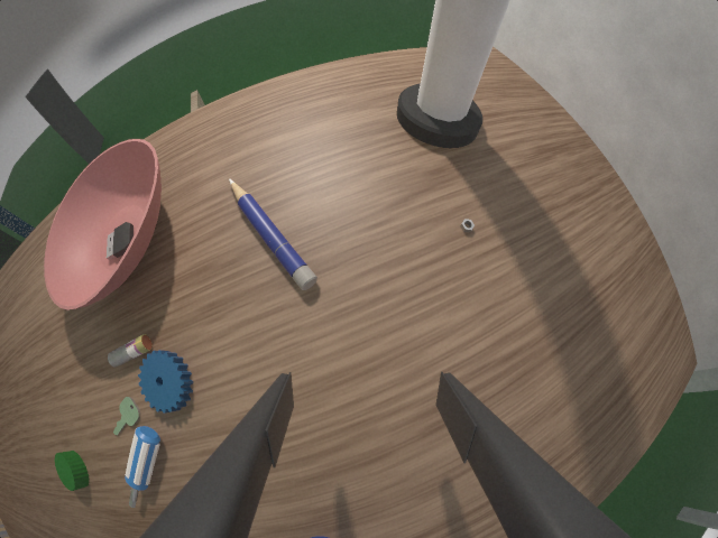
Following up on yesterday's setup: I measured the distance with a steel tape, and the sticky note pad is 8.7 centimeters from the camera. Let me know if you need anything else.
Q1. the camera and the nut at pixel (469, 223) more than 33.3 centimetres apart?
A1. no

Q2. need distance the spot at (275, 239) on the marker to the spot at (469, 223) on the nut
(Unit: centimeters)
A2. 15.3

